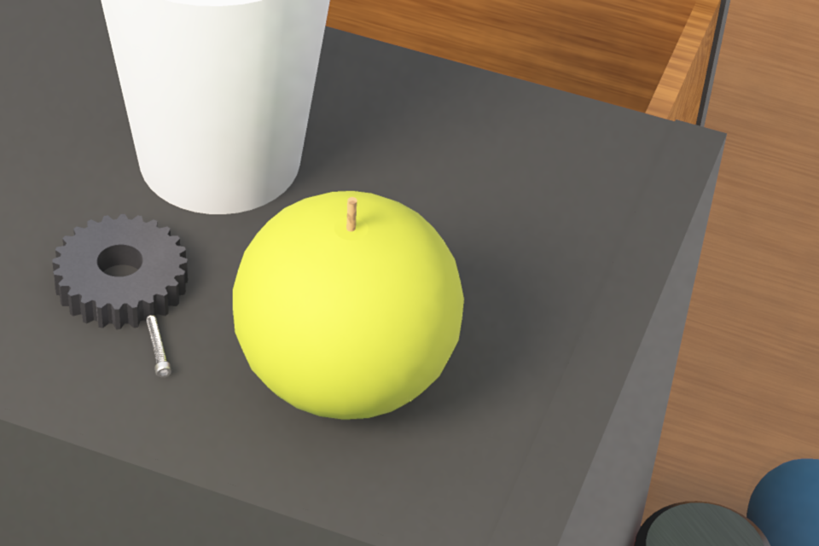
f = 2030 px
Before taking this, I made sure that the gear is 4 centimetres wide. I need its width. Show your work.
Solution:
True size = 4.0 cm, as given
So the width is 4.0 cm.
